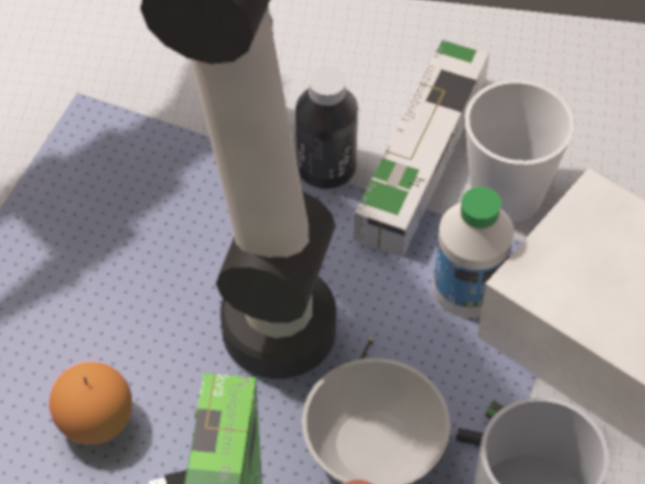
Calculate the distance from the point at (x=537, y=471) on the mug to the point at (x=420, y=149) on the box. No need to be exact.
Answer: about 29 cm
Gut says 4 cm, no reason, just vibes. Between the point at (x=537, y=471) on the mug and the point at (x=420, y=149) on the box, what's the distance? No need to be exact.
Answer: about 29 cm
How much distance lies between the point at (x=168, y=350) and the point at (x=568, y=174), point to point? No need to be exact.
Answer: about 38 cm
